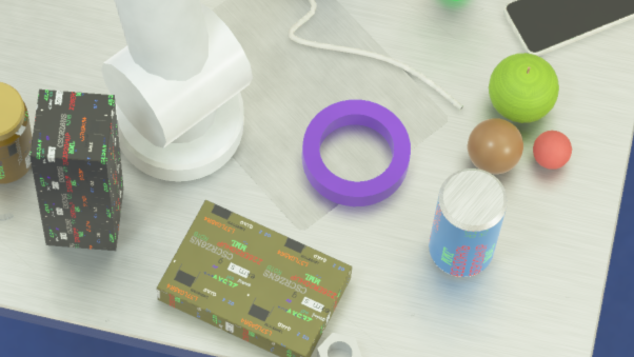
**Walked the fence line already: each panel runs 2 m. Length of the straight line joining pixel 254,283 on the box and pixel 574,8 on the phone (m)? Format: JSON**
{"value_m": 0.47}

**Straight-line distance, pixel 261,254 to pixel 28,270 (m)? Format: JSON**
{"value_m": 0.23}

